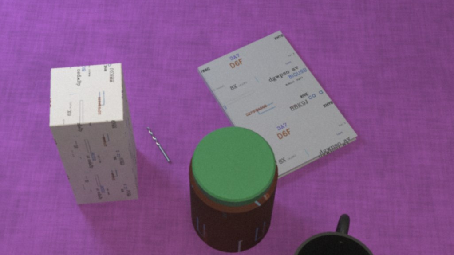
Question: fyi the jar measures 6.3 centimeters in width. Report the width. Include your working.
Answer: Real span ~ 6.3 cm, as given
Answer: 6.3 cm
